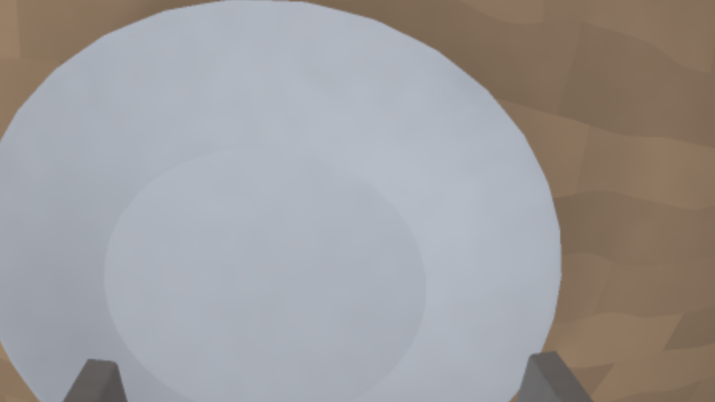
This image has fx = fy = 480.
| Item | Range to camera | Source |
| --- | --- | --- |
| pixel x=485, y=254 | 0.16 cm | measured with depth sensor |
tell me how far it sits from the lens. Roughly 0.164 m. The 0.16 cm figure must have the wrong number or unit.
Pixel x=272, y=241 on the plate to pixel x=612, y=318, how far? 0.164 m
